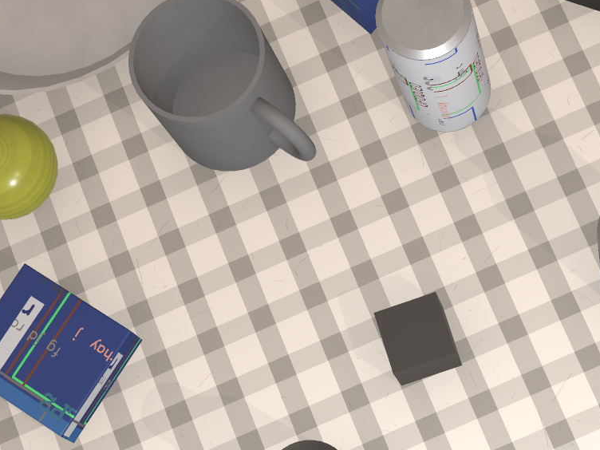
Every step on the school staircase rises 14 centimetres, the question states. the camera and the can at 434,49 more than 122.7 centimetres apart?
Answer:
no
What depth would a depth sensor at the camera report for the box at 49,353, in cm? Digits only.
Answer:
109.6
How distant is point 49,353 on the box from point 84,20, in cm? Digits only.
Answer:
22.1
